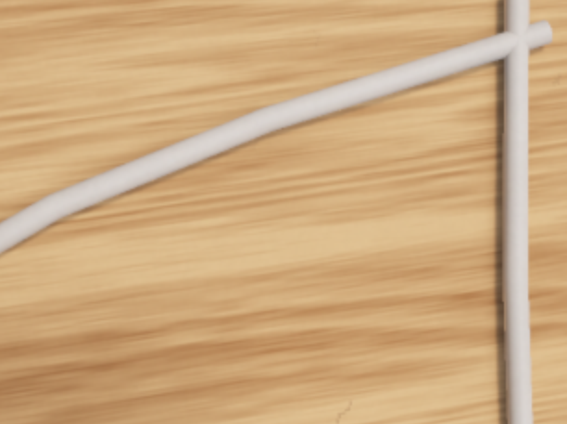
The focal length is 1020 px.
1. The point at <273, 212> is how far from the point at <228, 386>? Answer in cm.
3.3
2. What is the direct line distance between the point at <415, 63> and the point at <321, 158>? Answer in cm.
2.5
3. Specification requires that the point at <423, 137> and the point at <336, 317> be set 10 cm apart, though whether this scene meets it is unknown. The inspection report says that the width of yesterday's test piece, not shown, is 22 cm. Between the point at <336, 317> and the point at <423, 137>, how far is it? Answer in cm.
3.9
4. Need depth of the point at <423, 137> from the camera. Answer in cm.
19.7
